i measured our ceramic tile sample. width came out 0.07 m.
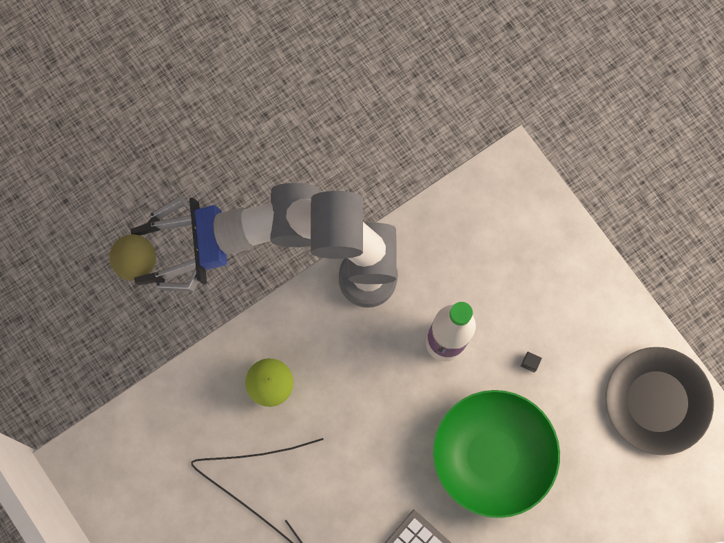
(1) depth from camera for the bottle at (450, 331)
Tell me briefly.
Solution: Seen from the camera, the bottle at (450, 331) lies at a depth of 1.89 m.
